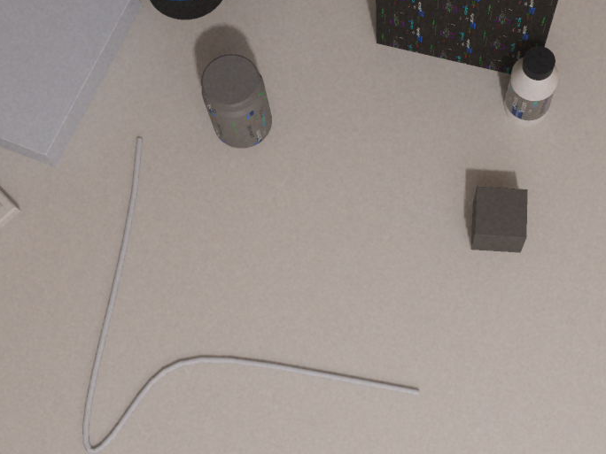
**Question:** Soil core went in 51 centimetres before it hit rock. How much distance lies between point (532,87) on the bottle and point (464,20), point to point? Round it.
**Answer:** About 9 centimetres.

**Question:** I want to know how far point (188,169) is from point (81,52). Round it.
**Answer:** About 16 centimetres.

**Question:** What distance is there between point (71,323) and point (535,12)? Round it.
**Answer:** About 53 centimetres.

